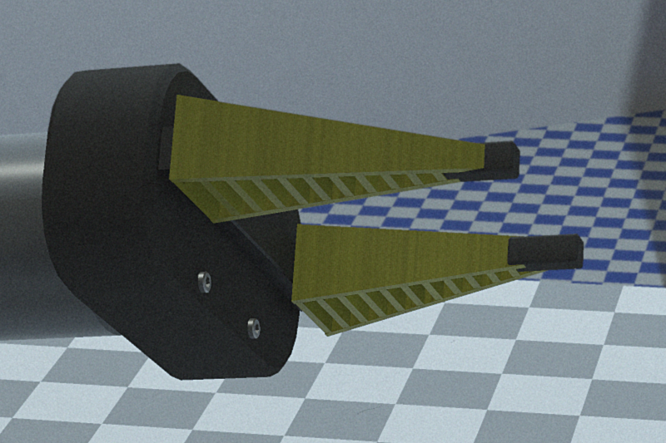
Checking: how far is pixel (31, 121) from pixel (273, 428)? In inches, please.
around 102.8 in

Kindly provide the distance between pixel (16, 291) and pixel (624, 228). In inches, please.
around 108.5 in

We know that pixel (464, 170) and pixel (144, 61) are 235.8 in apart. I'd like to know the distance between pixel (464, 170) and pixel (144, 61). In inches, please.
235.8 in

